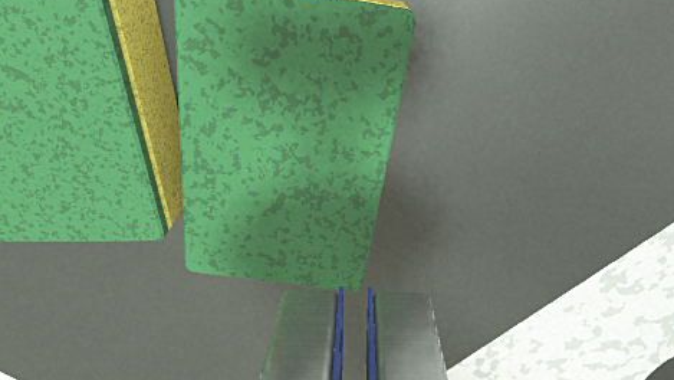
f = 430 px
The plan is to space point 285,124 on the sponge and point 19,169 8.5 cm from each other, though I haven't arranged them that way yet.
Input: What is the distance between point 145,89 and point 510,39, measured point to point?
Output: around 13.4 cm
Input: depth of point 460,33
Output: around 15.9 cm
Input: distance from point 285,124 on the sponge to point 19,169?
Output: around 9.3 cm
